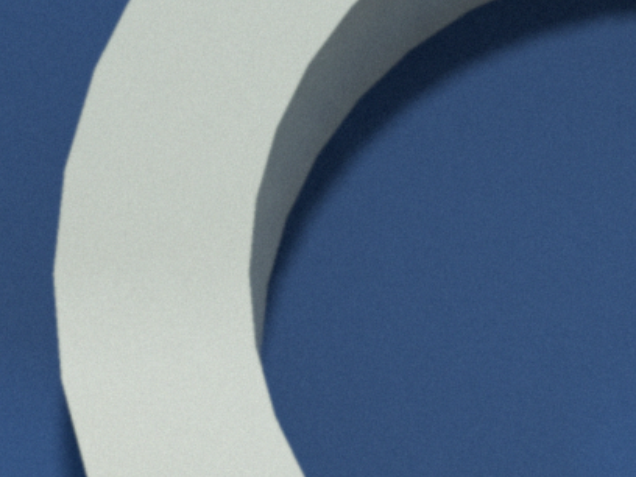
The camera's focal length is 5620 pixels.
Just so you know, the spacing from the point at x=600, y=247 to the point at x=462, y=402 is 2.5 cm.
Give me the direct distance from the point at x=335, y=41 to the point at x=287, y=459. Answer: 5.1 cm
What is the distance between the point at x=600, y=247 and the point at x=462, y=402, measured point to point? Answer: 2.5 cm
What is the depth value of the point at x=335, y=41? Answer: 63.8 cm
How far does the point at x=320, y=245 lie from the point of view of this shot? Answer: 65.9 cm
